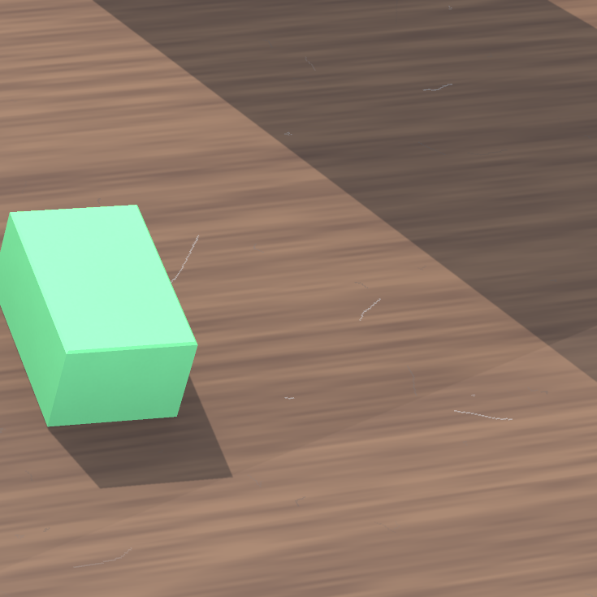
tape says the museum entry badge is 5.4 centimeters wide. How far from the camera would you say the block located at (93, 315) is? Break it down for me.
Real size ≈ 3.7 cm
Edge pixels: (15, 344), (170, 284)
Size in pixels = √((170 - 15)² + (344 - 284)²) = 166 px
Focal length ≈ 3850 px
Distance = focal length × real size / size in pixels = 3850 × 3.7 / 166 = 85.8 cm
